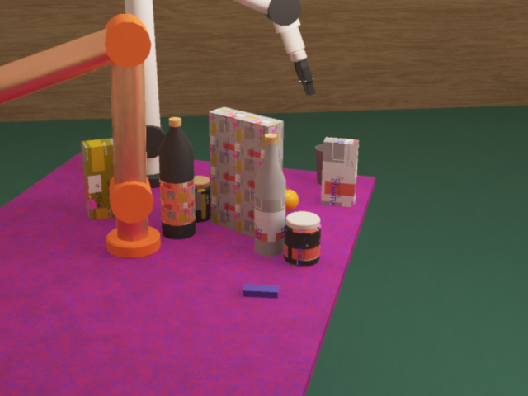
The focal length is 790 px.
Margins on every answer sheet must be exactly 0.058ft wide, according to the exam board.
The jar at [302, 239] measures 0.3ft across.
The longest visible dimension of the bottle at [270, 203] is 1ft.
